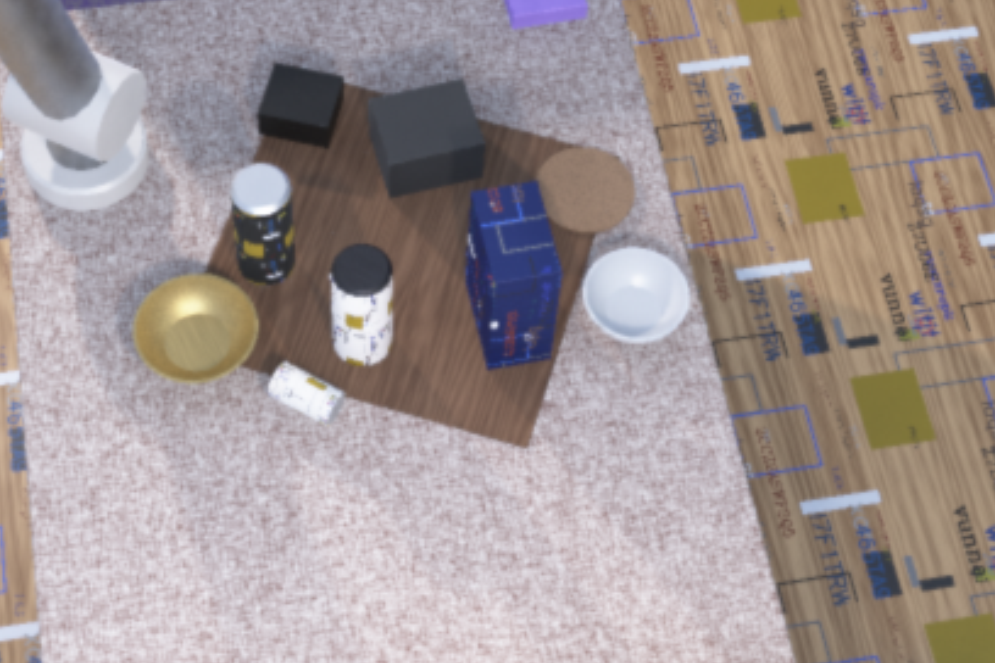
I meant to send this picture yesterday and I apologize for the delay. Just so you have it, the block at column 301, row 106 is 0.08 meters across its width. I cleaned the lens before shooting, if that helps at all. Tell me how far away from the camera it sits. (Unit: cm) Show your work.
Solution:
Actual size ≈ 8.0 cm (given)
Edges: (264, 98), (338, 112)
Size in pixels = √((338 - 264)² + (112 - 98)²) = 75 px
Focal length ≈ 2270 px
Distance from the camera = focal length × actual size / size in pixels = 2270 × 8.0 / 75 = 242.1 cm
